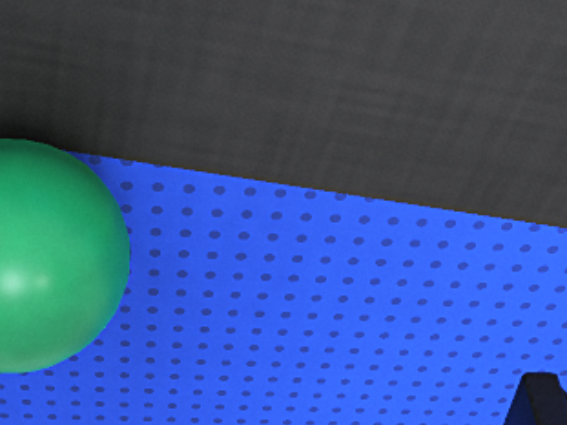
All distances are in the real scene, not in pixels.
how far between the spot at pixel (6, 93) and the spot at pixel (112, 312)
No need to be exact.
Approx. 6cm.
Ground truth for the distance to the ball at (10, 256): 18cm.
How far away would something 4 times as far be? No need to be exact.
72cm.
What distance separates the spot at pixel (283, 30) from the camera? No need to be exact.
Approx. 20cm.
